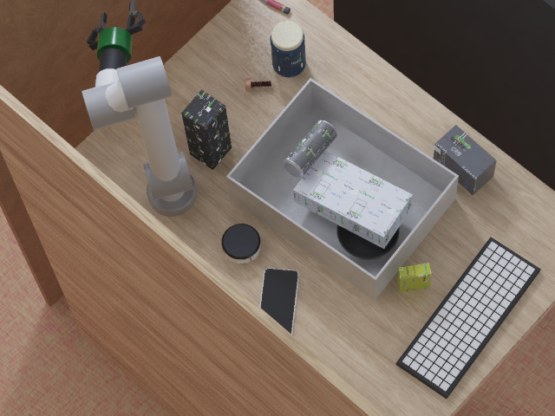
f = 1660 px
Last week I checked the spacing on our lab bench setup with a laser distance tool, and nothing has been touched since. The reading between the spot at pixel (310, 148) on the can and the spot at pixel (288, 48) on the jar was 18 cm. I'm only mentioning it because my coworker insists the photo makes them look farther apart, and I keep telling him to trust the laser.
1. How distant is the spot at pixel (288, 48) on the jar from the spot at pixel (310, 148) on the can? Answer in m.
0.18
